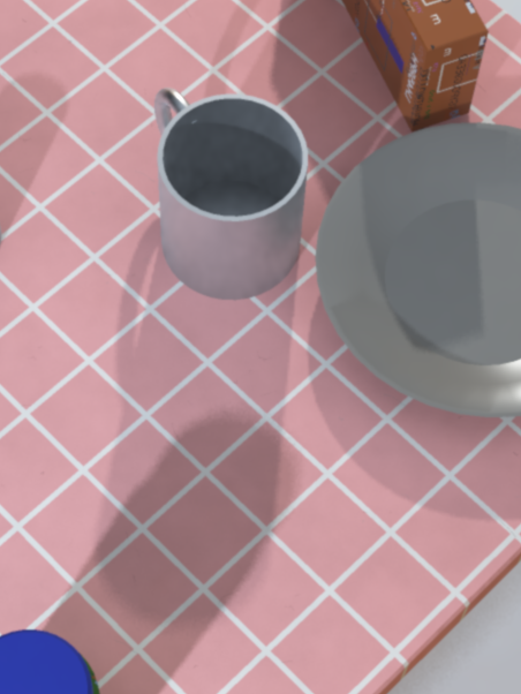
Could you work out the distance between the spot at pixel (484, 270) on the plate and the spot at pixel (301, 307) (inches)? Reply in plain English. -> ~4.4in
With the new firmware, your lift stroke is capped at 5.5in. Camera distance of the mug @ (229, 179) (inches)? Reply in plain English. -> Somewhere near 41.2in.
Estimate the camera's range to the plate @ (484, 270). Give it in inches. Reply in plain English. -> Around 40.3in.
